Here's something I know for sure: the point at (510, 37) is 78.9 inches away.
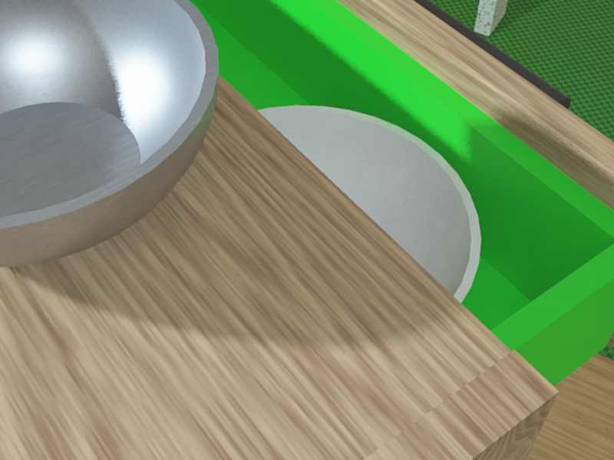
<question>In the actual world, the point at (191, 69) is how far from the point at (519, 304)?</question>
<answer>5.7 inches</answer>
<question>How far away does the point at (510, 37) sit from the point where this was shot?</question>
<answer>78.9 inches</answer>
